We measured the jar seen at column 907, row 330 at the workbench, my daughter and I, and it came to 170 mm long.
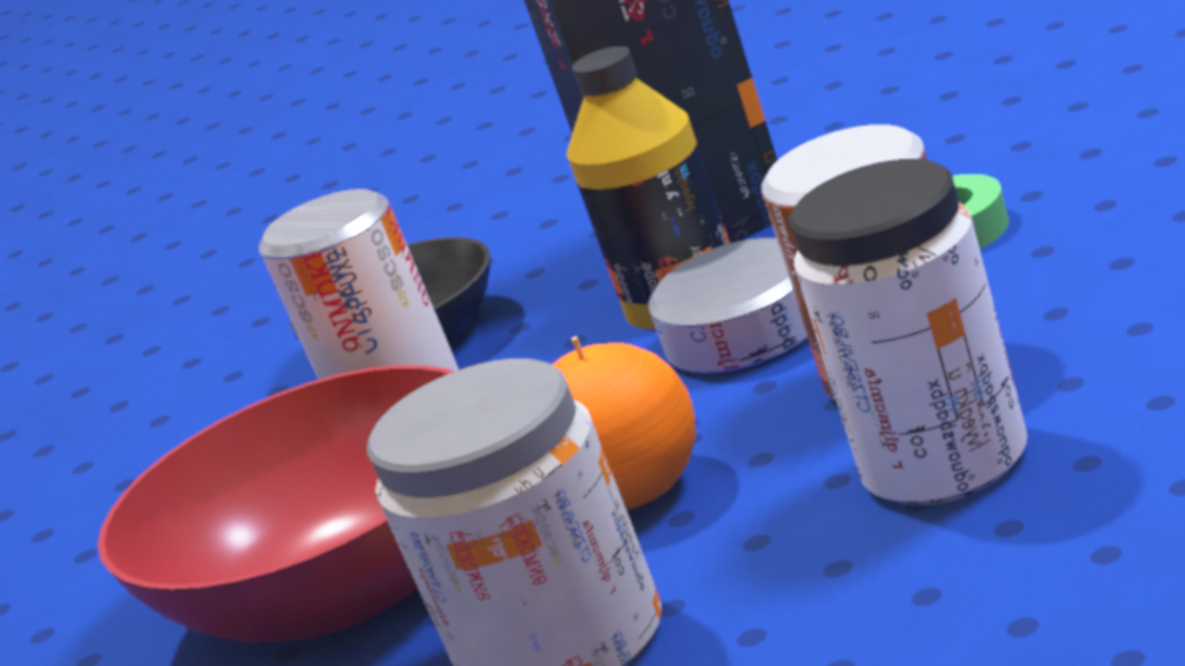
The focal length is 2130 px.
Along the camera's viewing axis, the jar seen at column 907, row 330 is 1016 mm out.
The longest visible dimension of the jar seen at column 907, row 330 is 170 mm.
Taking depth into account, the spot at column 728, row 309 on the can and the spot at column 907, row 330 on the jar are 247 mm apart.
